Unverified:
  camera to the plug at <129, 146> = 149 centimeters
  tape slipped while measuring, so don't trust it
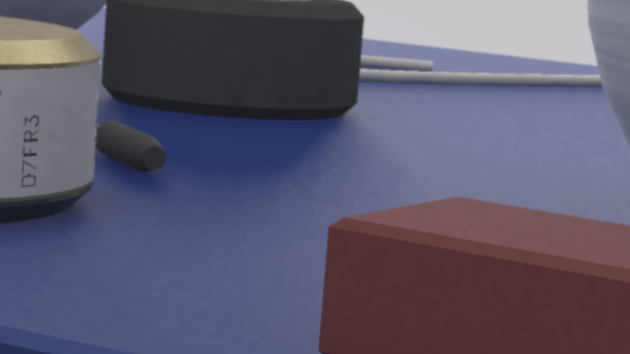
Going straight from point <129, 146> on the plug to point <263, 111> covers 13 centimeters.
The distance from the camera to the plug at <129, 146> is 44 centimeters.
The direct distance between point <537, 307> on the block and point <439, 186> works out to 21 centimeters.
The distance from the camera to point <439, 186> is 46 centimeters.
